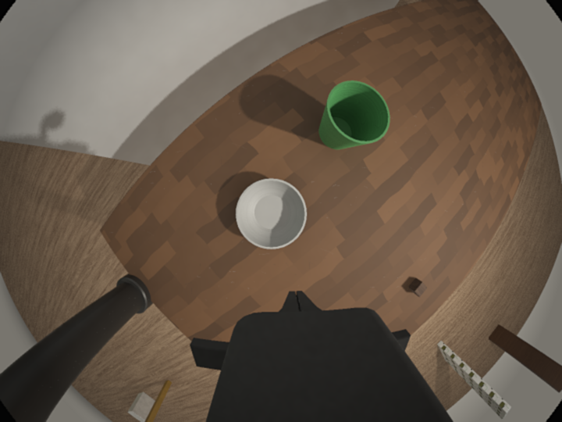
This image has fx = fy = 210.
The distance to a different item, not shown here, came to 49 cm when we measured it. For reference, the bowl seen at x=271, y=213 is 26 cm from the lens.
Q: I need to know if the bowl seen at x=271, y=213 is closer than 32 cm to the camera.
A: yes
